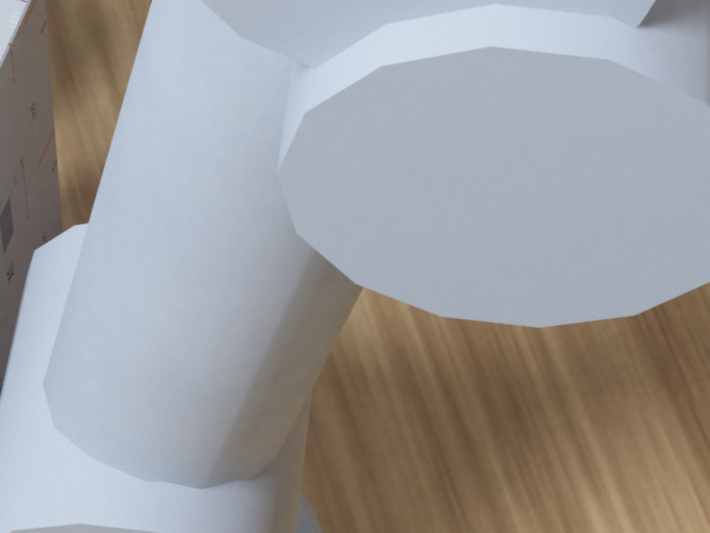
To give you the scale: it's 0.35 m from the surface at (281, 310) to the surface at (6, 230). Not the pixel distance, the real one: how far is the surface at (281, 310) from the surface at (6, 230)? 0.35 m
